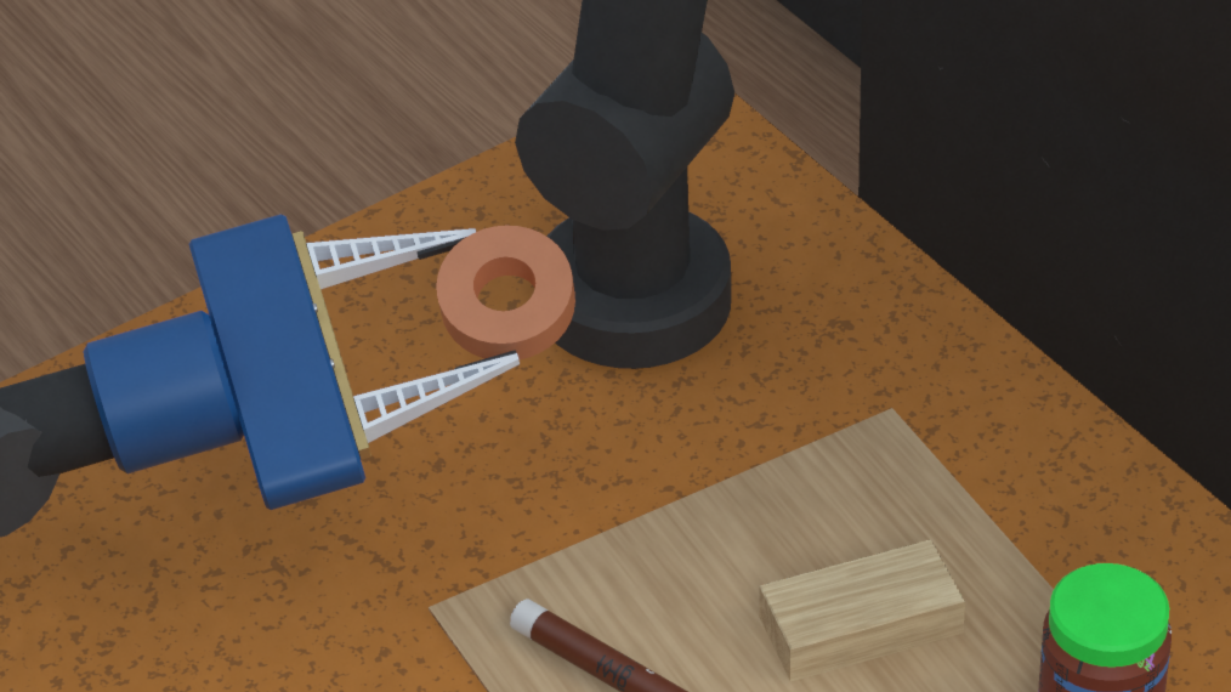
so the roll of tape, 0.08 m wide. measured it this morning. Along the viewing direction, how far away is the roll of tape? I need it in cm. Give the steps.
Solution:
True span ~ 8.0 cm (your figure)
Edges: (437, 293), (573, 293)
Span in the image = 573 - 437 = 136 px
Focal length ~ 3460 px
Distance = focal length * true span / span in the image = 3460 * 8.0 / 136 = 203.5 cm
